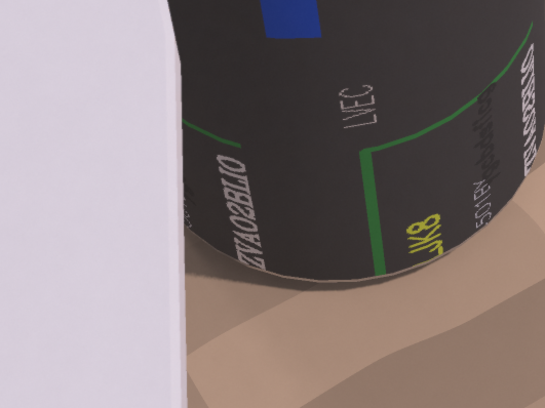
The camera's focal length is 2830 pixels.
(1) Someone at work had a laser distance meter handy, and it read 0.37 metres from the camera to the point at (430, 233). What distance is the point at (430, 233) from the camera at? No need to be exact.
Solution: That's 0.37 metres.
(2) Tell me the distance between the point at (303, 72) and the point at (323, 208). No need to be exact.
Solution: Straight line: 0.03 metres.
